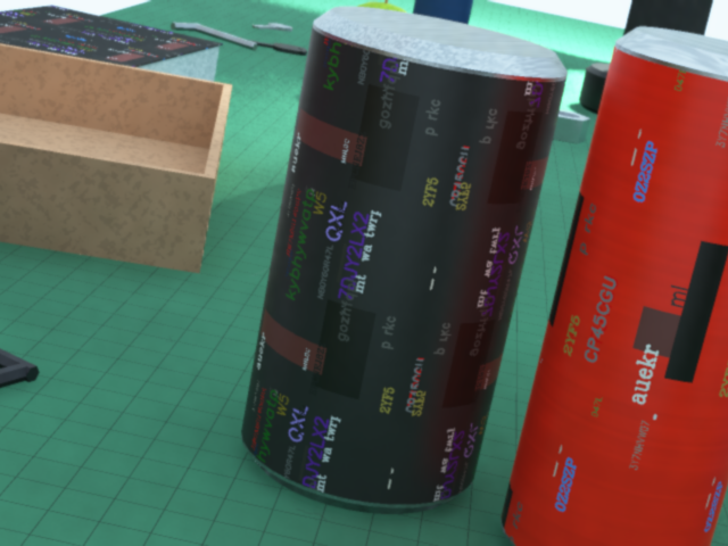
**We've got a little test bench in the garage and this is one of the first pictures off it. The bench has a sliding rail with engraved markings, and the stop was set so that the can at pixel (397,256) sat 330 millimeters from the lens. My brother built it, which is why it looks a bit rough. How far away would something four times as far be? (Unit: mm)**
1320 millimeters

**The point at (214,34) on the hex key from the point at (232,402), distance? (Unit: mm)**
756 millimeters

